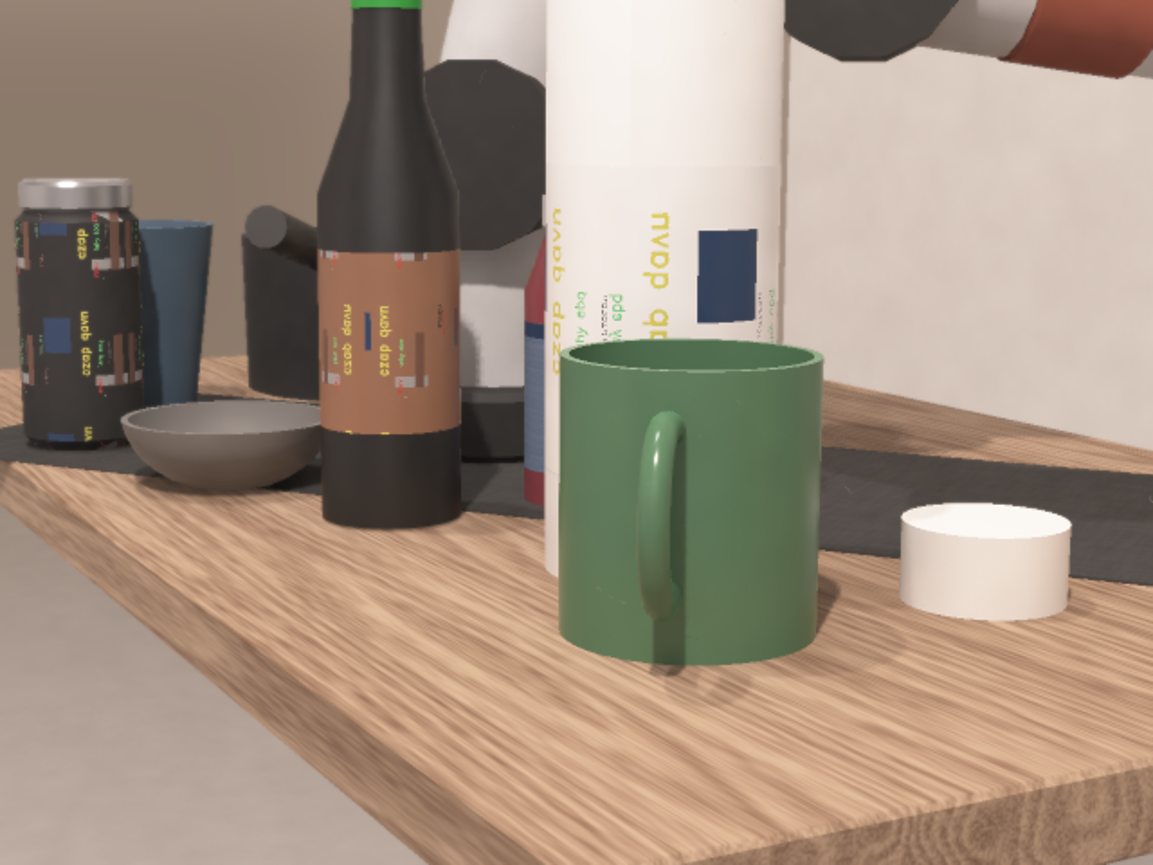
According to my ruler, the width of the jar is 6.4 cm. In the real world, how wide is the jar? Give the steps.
Physical span: about 6.4 cm, as given
So the width is 6.4 cm.
